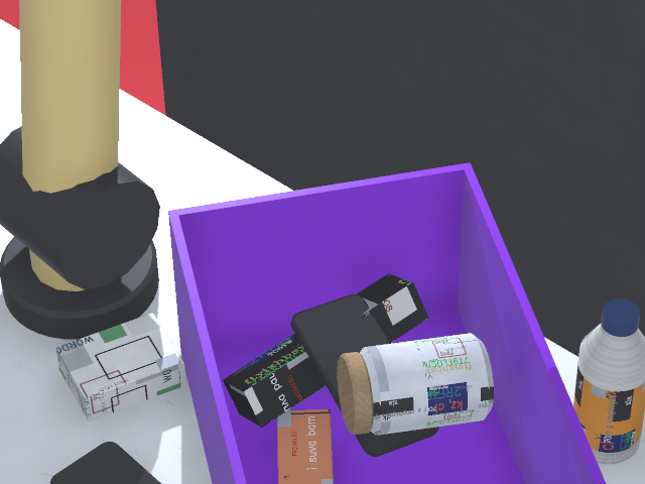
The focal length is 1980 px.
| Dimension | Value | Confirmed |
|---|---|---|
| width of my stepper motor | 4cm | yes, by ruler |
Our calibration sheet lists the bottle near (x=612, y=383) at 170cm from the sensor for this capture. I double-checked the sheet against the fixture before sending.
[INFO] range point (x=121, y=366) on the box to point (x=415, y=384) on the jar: 31cm
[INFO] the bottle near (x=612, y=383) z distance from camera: 170cm
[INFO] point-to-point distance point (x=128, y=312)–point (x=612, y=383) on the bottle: 48cm
